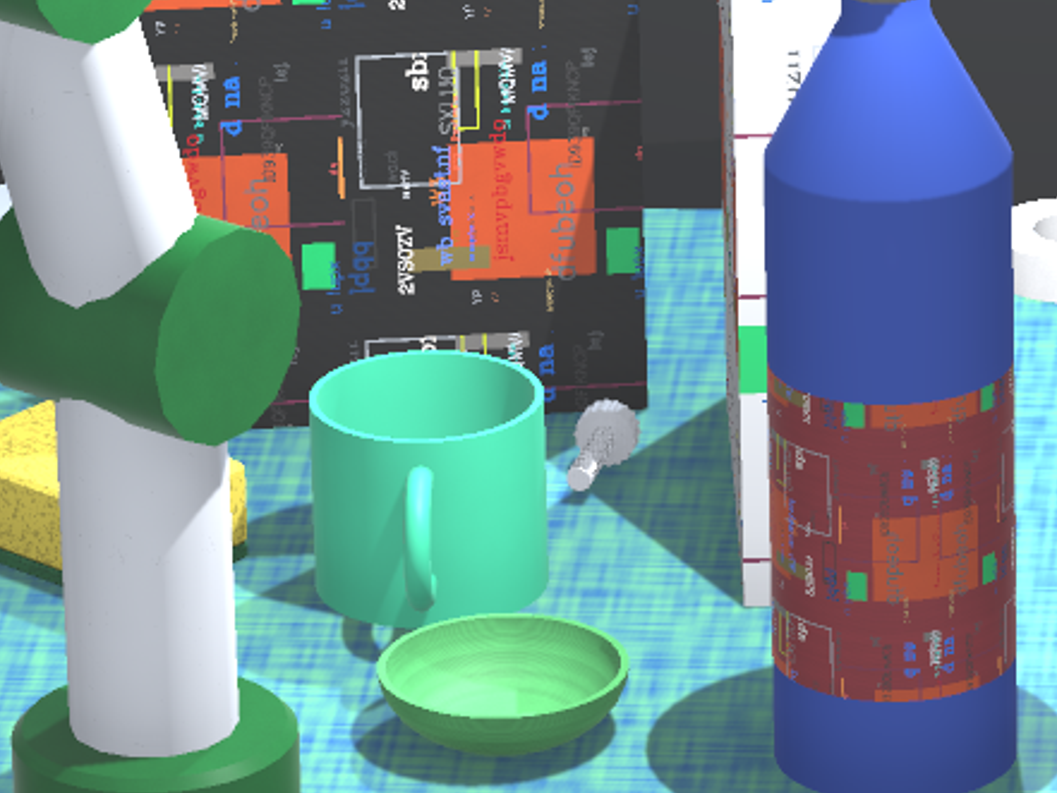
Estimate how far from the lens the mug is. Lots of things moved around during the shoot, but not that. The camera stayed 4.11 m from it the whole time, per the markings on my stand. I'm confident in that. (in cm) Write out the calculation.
Distance from the camera ≈ 411.0 cm (given)
There's nothing to calculate: the depth is 411.0 cm.
